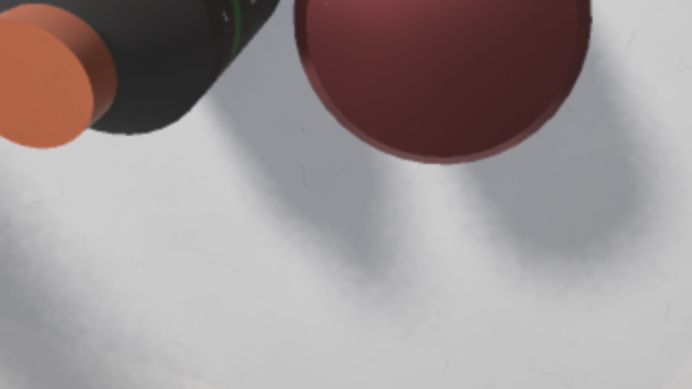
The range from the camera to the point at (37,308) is 15 inches.
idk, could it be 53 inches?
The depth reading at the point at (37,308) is 15 inches.
